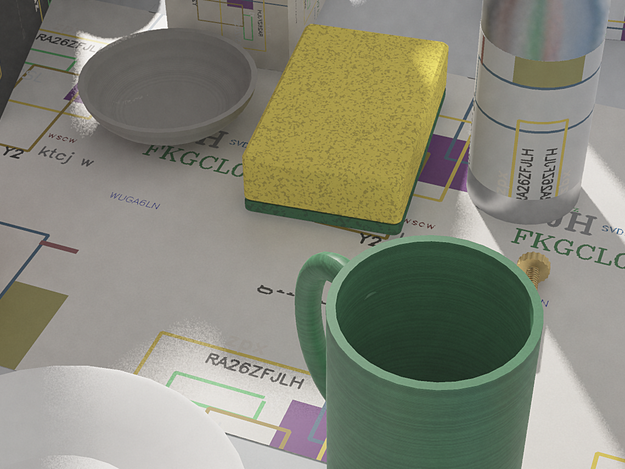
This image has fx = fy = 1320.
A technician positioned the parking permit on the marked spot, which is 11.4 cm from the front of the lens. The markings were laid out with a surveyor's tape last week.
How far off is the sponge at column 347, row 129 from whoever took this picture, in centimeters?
Measured from the camera, the sponge at column 347, row 129 is 60.5 cm away.
